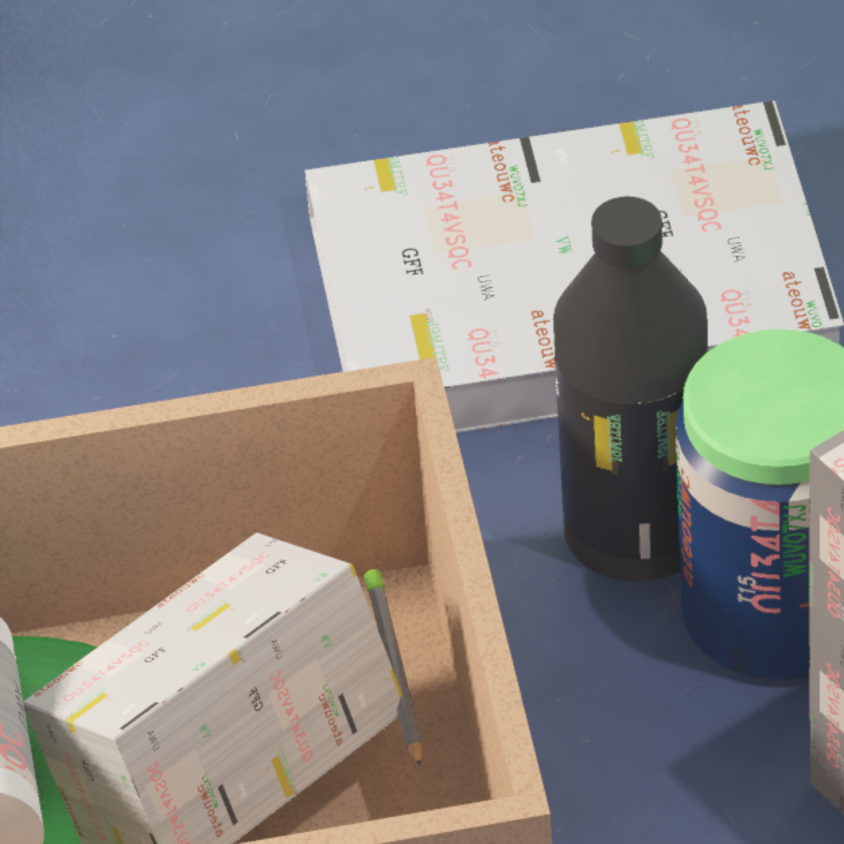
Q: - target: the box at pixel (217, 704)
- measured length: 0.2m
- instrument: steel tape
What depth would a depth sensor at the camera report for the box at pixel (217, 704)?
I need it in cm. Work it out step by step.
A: True size: about 20.0 cm (as stated)
Edge pixels: (68, 815), (365, 600)
Size in the image = sqrt((365 - 68)^2 + (815 - 600)^2) = 367 px
Focal length: about 5290 px
Distance = focal length * true size / size in the image = 5290 * 20.0 / 367 = 288.3 cm
